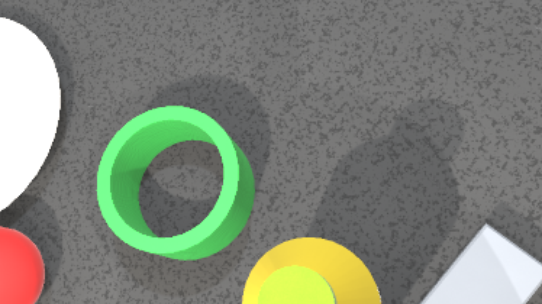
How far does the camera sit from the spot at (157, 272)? ~0.403m.
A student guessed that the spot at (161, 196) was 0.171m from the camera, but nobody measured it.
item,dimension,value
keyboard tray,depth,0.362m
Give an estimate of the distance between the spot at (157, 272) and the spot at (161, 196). ~0.053m.
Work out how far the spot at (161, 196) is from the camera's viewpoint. ~0.417m.
